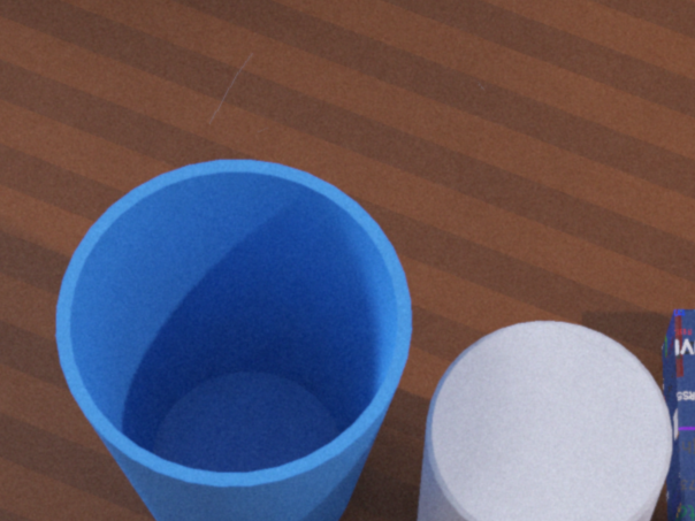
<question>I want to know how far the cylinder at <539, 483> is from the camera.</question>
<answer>The cylinder at <539, 483> sits 21.2 inches from the camera.</answer>
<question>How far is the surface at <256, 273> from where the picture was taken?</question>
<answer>In camera coordinates, the surface at <256, 273> has a depth of 23.3 inches.</answer>
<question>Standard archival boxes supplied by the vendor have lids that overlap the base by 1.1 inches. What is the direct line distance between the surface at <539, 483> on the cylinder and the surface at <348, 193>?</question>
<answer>Straight-line distance, the surface at <539, 483> on the cylinder to the surface at <348, 193>: 5.7 inches.</answer>
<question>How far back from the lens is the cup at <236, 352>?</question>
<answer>The cup at <236, 352> is at a depth of 24.6 inches.</answer>
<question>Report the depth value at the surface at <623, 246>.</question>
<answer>The z-distance from the camera to the surface at <623, 246> is 25.7 inches.</answer>
